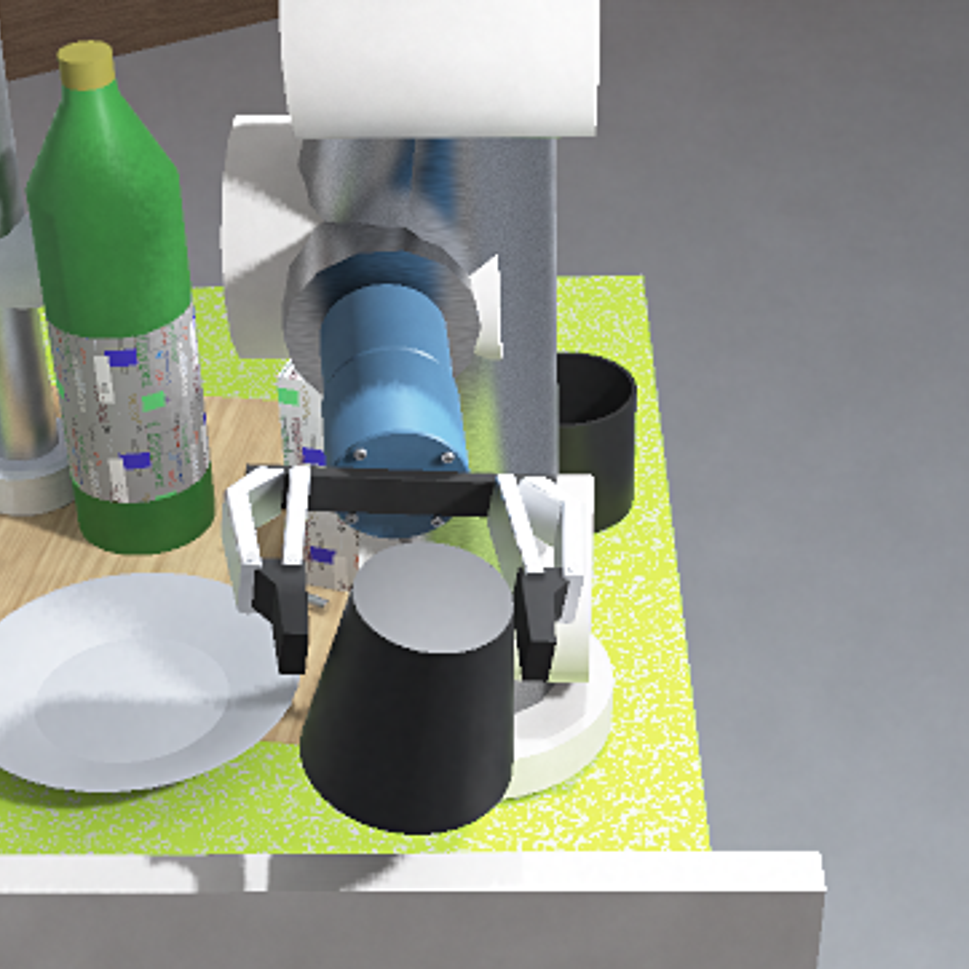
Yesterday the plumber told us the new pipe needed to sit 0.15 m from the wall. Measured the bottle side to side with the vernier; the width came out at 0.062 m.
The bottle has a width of 0.062 m.
